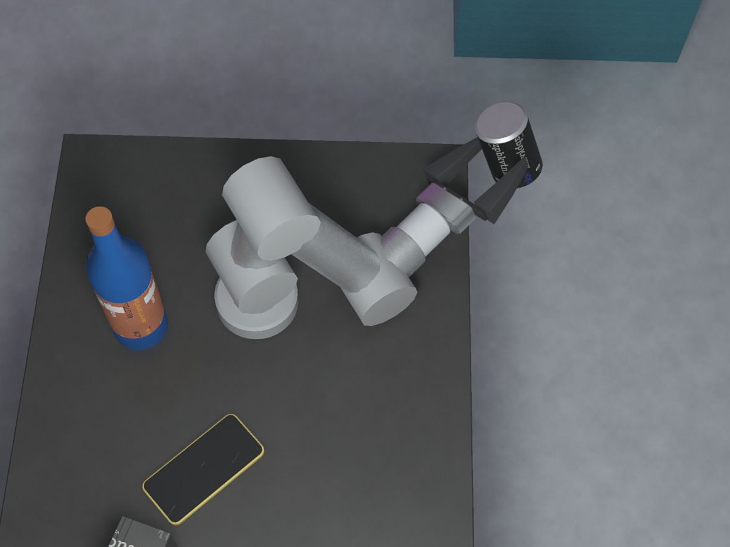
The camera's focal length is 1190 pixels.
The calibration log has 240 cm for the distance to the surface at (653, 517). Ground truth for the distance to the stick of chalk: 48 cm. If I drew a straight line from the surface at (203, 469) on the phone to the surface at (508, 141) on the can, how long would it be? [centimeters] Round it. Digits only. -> 64
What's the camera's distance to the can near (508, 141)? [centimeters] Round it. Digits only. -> 173
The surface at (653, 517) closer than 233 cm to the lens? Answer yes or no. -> no
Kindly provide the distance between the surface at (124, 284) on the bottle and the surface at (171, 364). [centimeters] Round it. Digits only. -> 21
